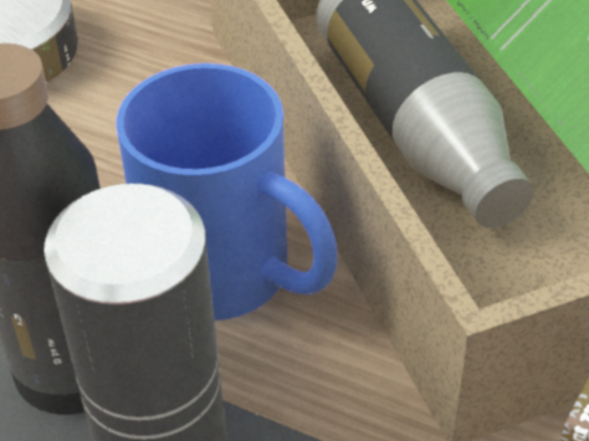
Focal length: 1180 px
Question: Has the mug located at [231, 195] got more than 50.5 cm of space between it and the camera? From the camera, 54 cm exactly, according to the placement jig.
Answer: yes

